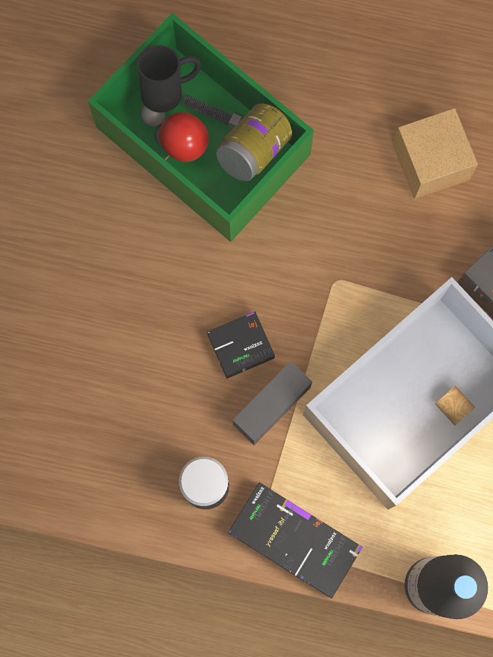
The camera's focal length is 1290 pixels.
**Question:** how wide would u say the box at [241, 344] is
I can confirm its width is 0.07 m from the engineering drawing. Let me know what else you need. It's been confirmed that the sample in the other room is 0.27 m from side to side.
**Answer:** 0.07 m.

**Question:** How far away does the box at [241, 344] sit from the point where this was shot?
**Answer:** ~1.69 m.

